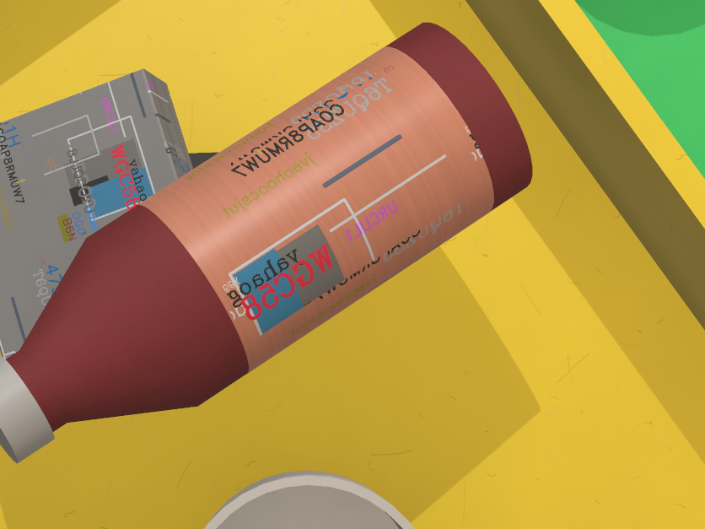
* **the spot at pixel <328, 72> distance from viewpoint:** 89.4 cm
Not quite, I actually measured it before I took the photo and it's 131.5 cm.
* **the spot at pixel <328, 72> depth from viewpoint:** 131.5 cm
